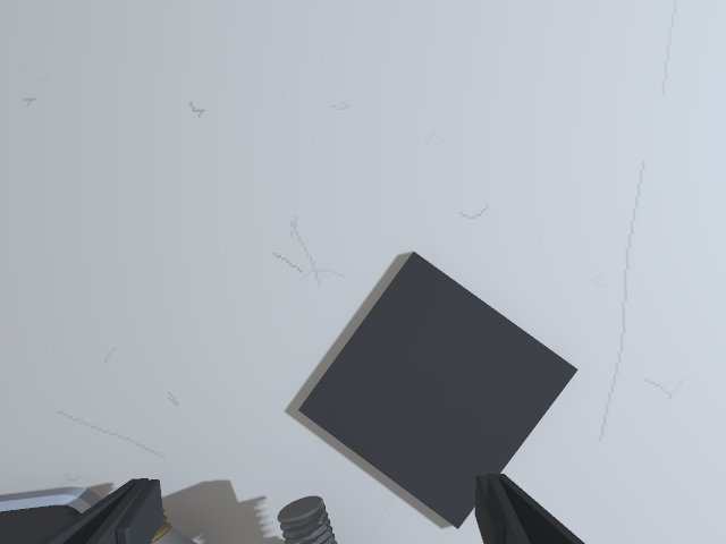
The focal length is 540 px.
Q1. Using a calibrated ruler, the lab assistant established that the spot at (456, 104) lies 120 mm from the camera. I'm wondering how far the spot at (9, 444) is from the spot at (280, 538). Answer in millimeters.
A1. 68 mm.

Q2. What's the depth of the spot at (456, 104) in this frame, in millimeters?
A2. 120 mm.

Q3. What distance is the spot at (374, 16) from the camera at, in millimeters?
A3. 121 mm.

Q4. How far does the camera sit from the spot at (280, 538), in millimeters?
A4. 123 mm.

